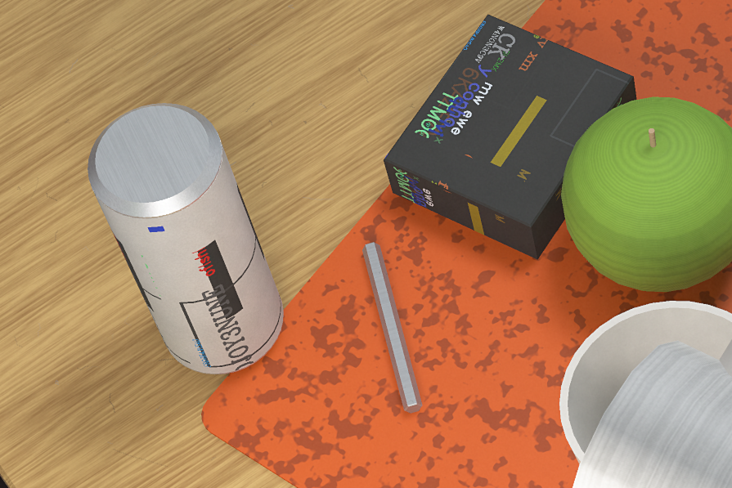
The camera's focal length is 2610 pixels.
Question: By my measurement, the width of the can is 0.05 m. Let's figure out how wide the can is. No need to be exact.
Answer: The width of the can is 0.05 m.

